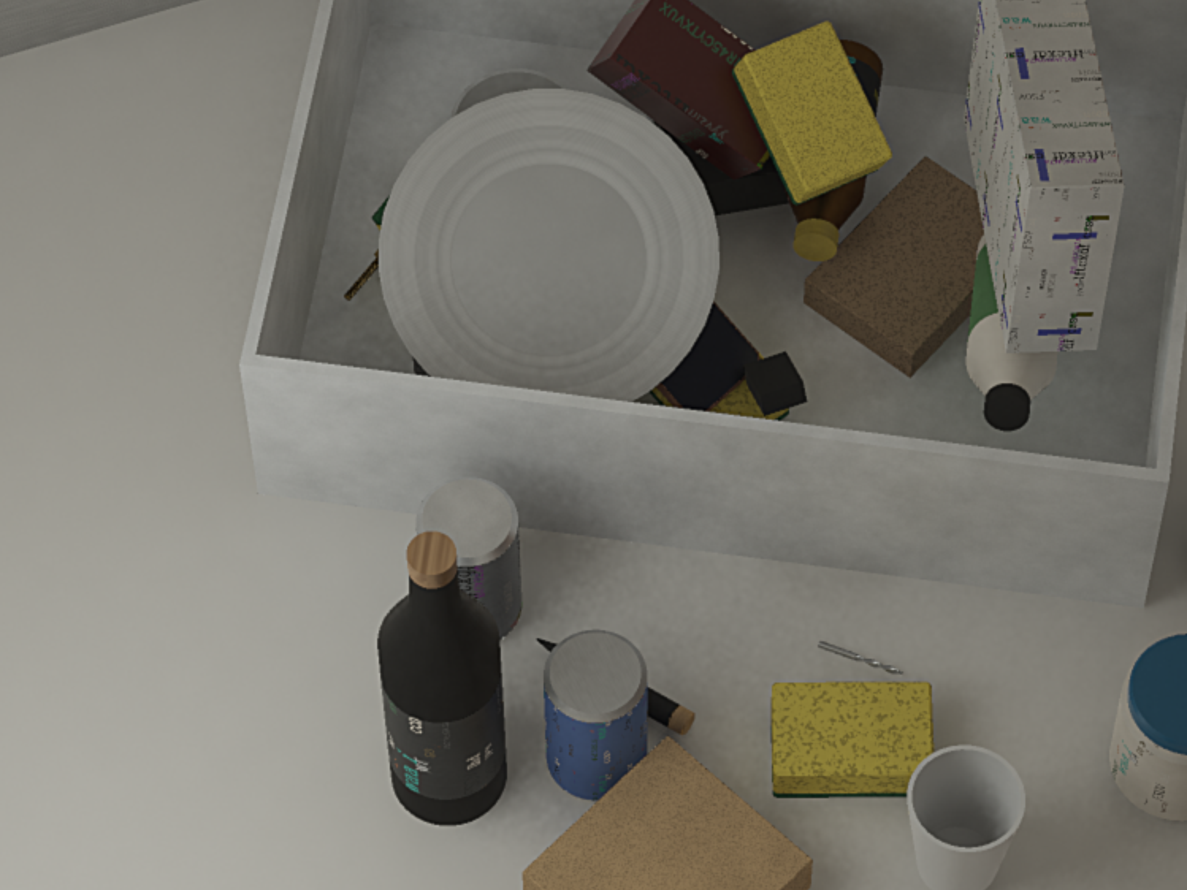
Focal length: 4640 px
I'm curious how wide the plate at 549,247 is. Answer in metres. 0.22 m.
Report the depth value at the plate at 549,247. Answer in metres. 3.1 m.
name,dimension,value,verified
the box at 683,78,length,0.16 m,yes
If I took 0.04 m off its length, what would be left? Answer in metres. 0.12 m.
